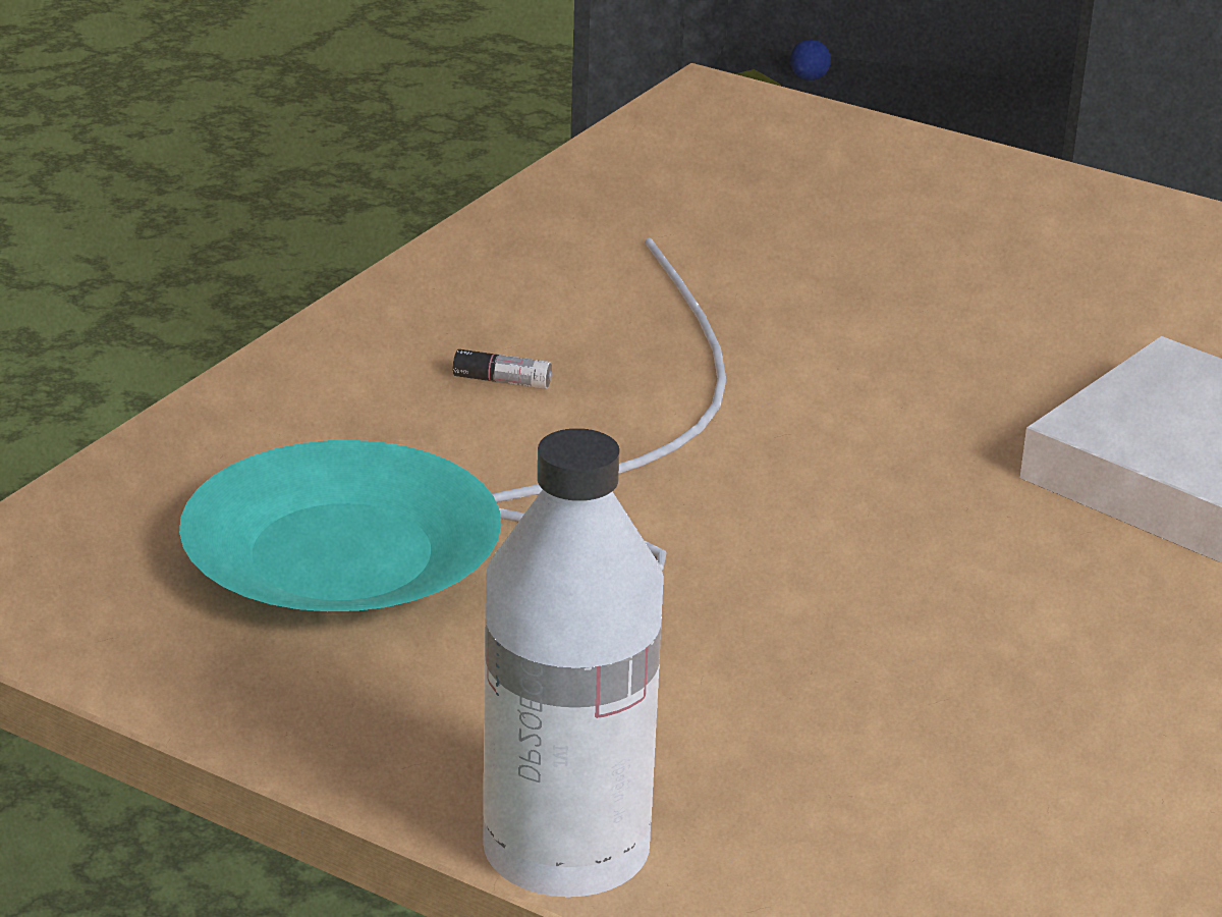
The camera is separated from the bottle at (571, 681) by 98.5 centimeters.
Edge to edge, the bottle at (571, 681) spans 6.5 centimeters.
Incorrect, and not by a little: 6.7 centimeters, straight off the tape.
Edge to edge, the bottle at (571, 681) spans 6.7 centimeters.
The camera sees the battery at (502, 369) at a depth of 141.5 centimeters.
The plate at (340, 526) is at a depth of 128.9 centimeters.
